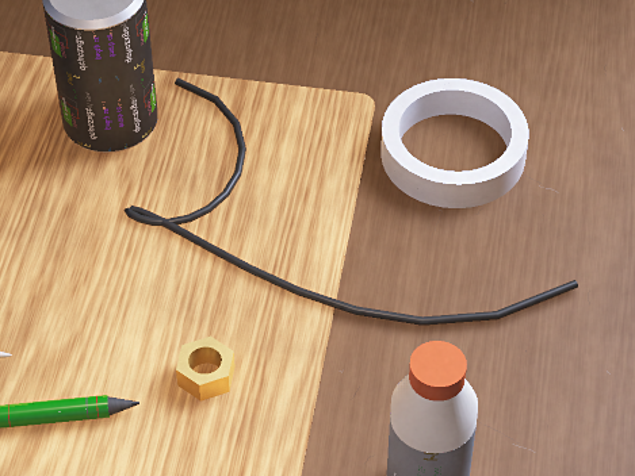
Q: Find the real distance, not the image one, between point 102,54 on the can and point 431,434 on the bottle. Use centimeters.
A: 34.6 cm
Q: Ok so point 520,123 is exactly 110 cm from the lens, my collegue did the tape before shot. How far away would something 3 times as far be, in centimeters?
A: 330 cm
